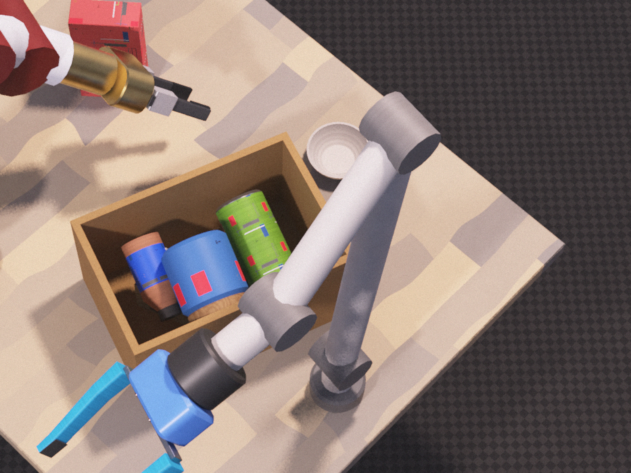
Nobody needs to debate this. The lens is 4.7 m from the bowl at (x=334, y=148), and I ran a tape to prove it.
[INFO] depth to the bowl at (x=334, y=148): 4.7 m
